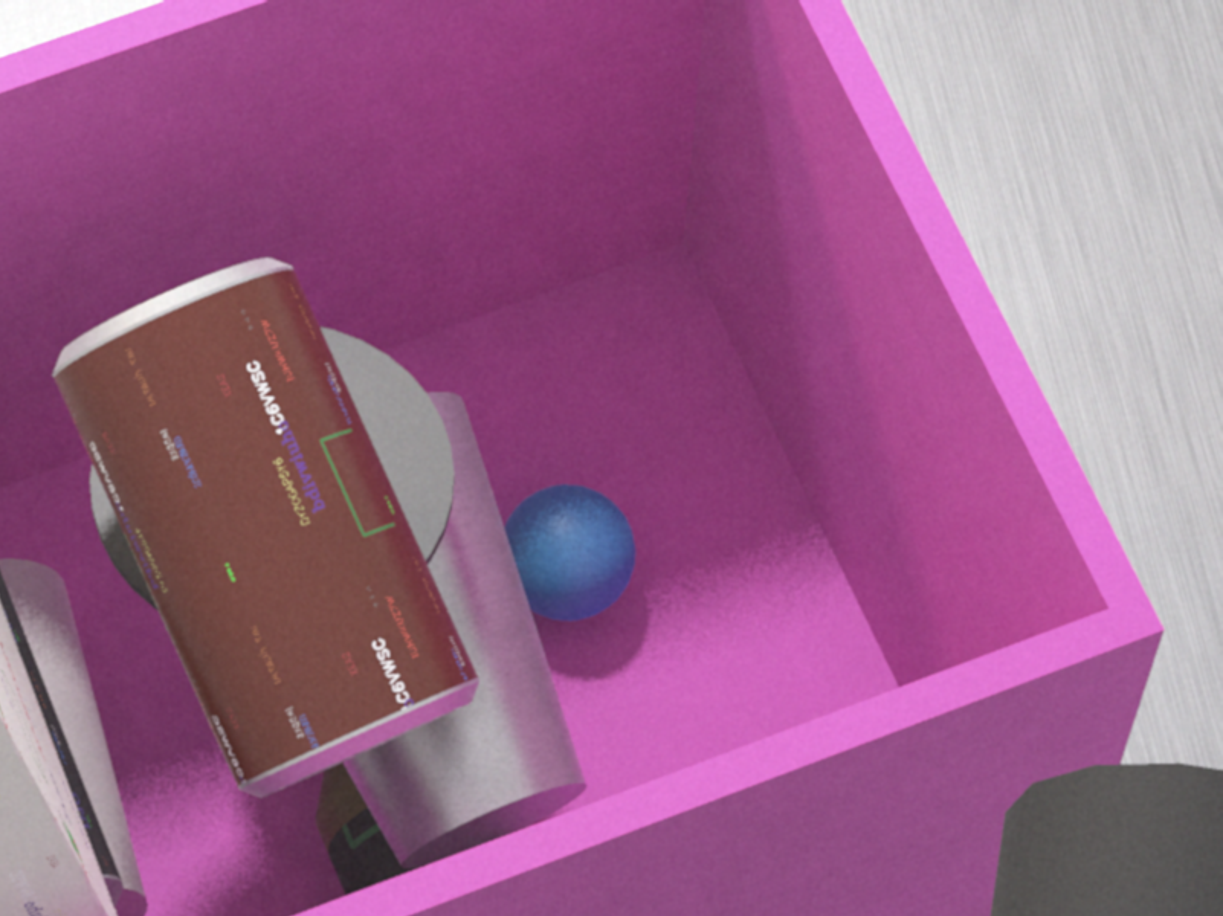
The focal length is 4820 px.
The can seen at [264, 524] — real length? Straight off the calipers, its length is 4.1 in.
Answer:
I'll go with the given 4.1 in.
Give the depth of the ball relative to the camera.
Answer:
The depth is 46.5 in.
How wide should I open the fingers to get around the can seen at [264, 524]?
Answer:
2.2 in wide.
